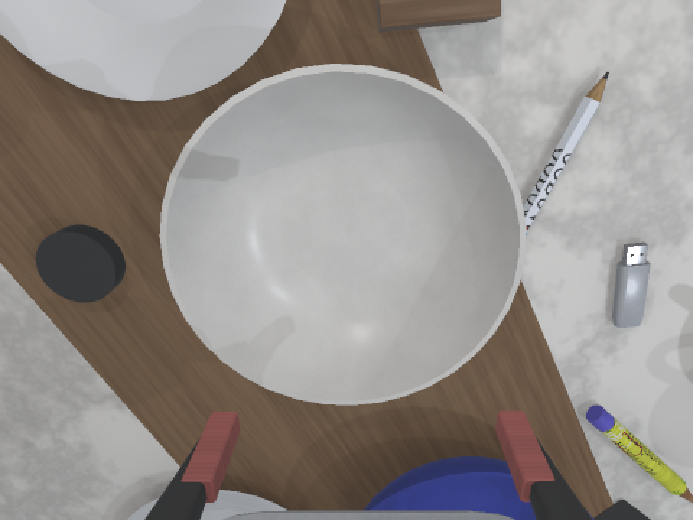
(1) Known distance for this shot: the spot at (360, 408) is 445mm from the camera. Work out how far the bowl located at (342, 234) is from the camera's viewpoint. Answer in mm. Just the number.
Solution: 371
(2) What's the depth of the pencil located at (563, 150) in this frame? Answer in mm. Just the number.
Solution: 336
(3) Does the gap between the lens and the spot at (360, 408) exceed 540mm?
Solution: no
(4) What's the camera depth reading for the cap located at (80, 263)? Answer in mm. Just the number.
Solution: 376
